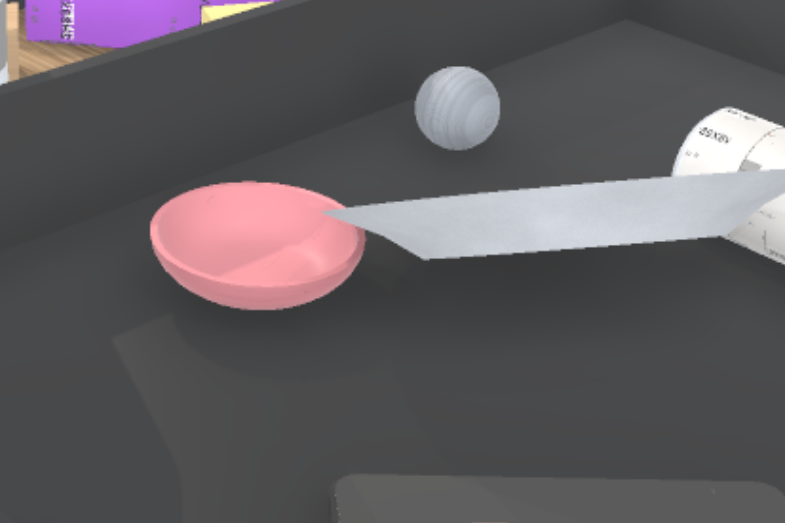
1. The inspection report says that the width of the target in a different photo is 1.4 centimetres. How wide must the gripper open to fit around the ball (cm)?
3.9 centimetres
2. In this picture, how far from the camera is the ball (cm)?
78.5 centimetres
